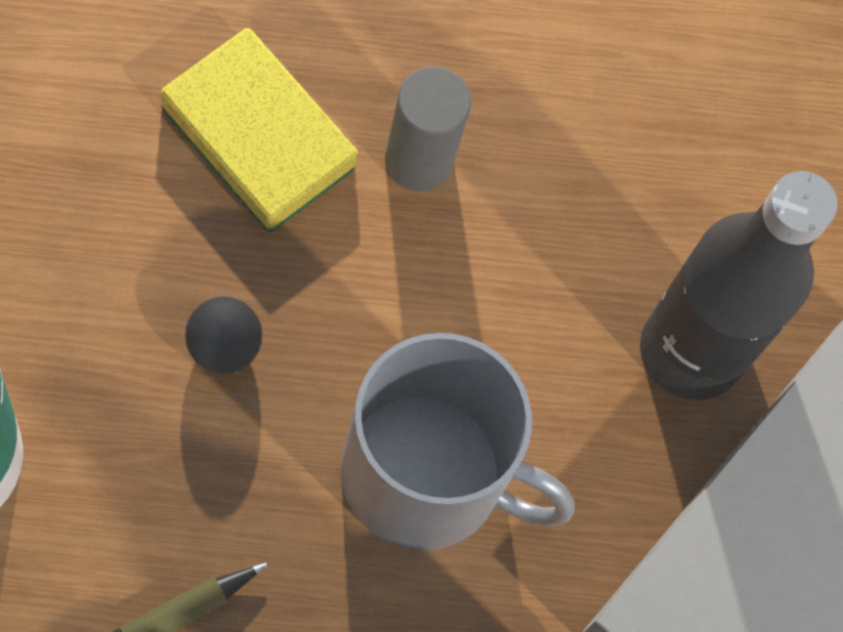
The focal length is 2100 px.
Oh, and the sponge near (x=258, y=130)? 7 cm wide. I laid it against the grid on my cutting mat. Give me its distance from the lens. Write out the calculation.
True span = 7.0 cm (from the question)
Edge pixels: (212, 168), (304, 89)
Apparent span = √((304 - 212)² + (168 - 89)²) = 121 px
Depth = focal length × true span / apparent span = 2100 × 7.0 / 121 = 121.5 cm
